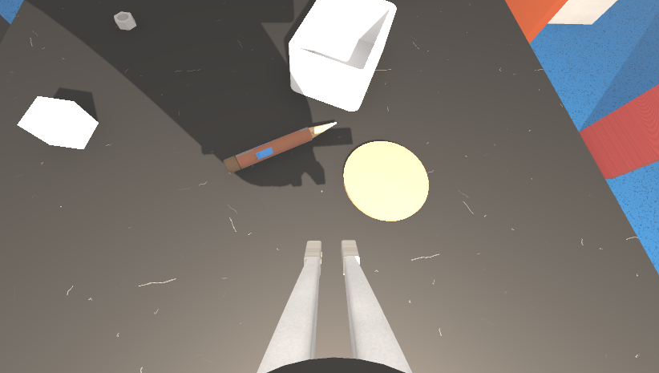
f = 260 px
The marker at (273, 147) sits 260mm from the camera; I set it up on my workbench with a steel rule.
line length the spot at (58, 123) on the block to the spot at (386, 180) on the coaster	302mm
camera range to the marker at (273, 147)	260mm
